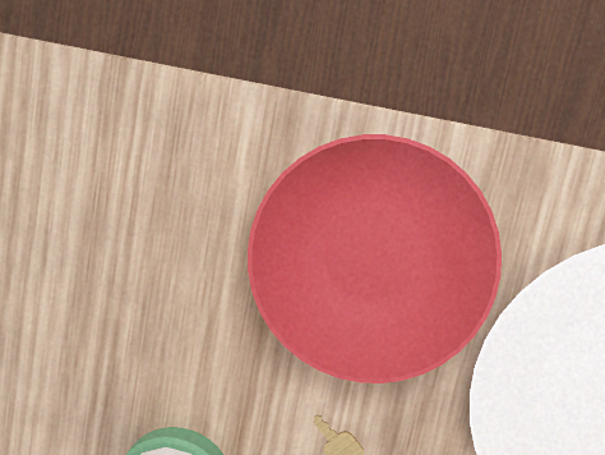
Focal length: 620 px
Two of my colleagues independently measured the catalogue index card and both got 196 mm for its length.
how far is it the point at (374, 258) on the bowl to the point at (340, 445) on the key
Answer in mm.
They're about 148 mm apart.
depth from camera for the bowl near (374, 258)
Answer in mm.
That's 444 mm.
